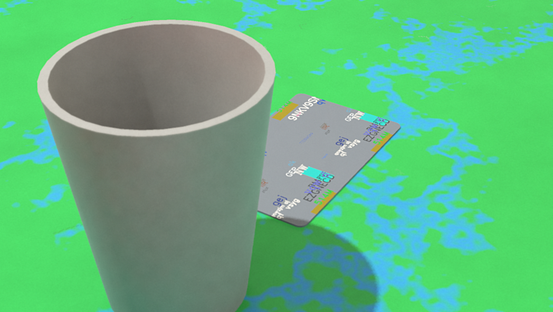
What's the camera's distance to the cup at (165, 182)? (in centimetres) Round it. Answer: About 25 cm
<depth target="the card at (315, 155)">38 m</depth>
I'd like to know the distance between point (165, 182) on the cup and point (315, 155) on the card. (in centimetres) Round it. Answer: About 14 cm
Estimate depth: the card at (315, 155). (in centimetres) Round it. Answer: Roughly 38 cm. The 38 m figure must have the wrong number or unit.
